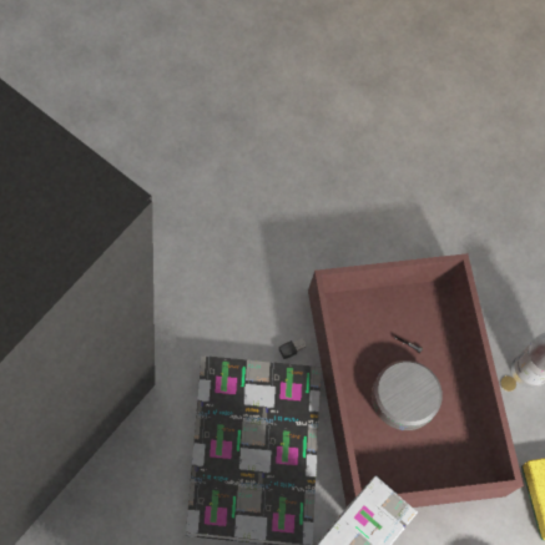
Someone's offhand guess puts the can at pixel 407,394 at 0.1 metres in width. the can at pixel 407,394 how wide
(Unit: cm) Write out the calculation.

Depth ≈ 142.3 cm
Edges: (382, 371), (430, 419)
Span in pixels = sqrt((430 - 382)^2 + (419 - 371)^2) = 68 px
Focal length ≈ 1130 px
Real span = depth * span in pixels / focal length = 142.3 * 68 / 1130 = 8.6 cm
